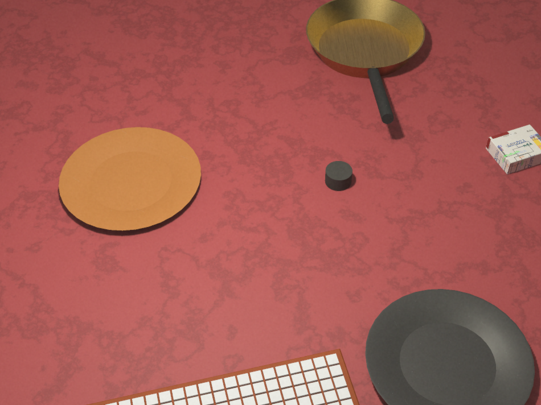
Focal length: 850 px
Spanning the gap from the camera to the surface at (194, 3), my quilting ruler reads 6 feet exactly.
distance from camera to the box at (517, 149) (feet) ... 4.9
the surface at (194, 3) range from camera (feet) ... 6
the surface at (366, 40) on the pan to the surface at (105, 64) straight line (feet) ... 1.7
